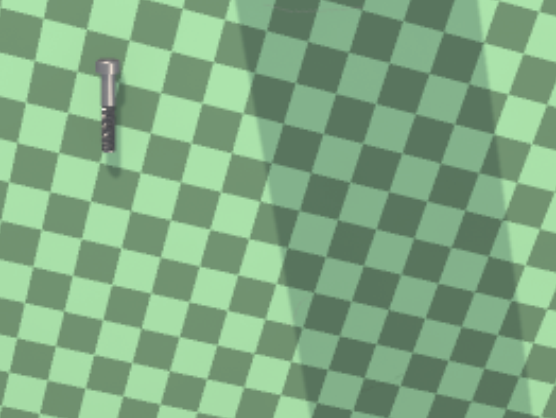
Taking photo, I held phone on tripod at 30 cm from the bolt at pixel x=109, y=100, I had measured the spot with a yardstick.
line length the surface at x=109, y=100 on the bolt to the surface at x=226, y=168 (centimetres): 4.7
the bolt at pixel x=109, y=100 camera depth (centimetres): 30
